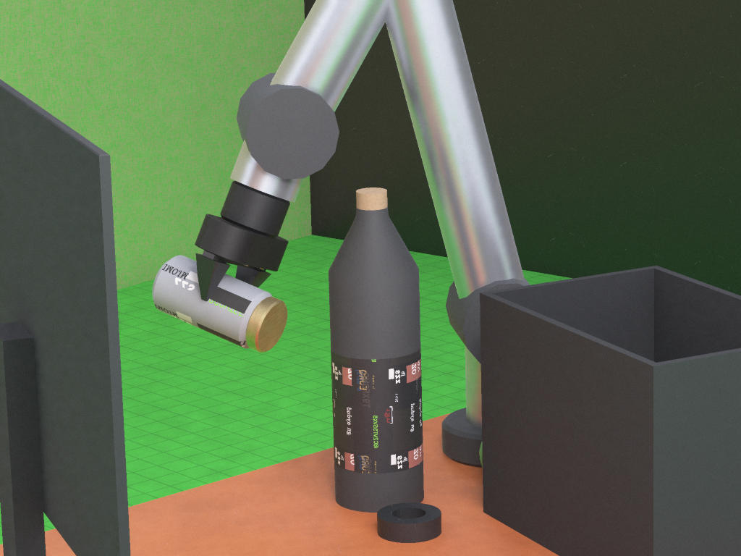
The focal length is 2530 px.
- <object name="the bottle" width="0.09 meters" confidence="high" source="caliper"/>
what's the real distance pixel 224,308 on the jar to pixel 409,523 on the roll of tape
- 0.32 meters
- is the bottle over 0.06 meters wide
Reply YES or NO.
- YES
